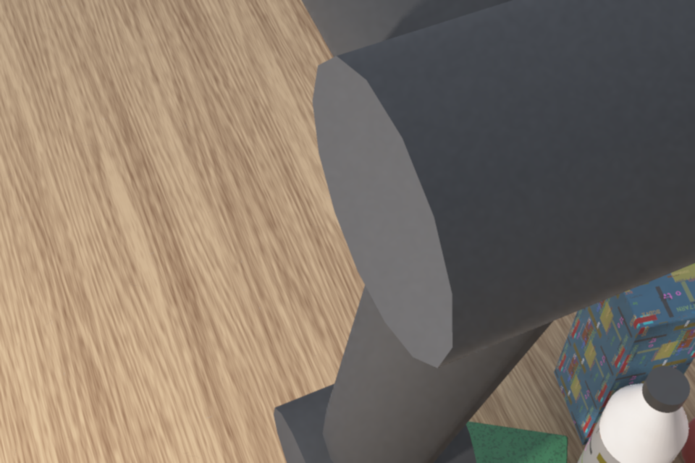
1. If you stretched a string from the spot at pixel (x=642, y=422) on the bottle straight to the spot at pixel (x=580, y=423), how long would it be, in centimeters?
Approx. 16.3 centimetres
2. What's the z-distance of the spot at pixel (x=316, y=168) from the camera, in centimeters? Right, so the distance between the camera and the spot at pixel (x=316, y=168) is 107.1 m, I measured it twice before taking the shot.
That 107.1 m doesn't fit this picture. I'd estimate 107.1 centimetres.
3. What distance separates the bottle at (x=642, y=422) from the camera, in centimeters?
Approx. 73.3 centimetres
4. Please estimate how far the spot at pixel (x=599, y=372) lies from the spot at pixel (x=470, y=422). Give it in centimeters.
Approx. 12.1 centimetres
